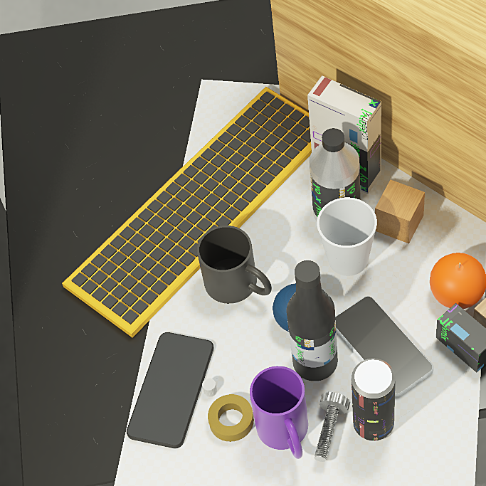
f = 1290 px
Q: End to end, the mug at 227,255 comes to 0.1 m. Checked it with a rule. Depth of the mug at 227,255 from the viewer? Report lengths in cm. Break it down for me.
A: True size: about 10.0 cm, as given
Edge pixels: (222, 225), (241, 300)
Size in the image = sqrt((241 - 222)^2 + (300 - 225)^2) = 77 px
Depth = focal length * true size / size in the image = 1290 * 10.0 / 77 = 167.5 cm
